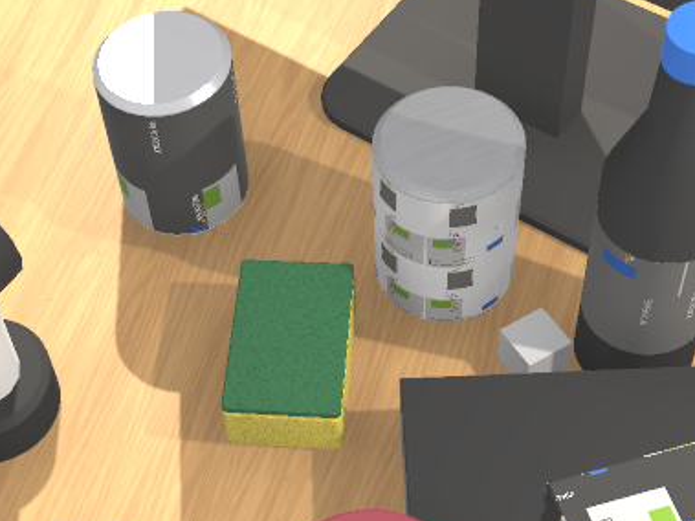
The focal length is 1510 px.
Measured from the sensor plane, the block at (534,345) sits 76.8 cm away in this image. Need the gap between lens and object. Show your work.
Depth ~ 76.8 cm, as given
There's nothing to calculate: the depth is 76.8 cm.
